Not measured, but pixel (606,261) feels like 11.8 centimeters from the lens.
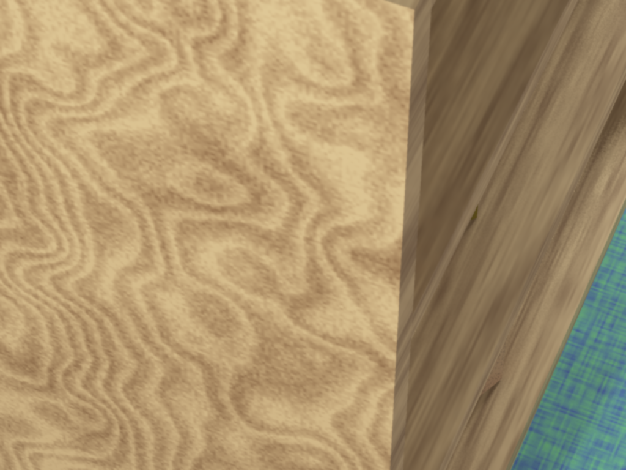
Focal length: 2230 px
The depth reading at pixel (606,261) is 124.5 centimeters.
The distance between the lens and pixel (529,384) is 117.4 centimeters.
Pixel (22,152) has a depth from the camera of 77.7 centimeters.
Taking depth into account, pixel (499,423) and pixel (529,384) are 3 centimeters apart.
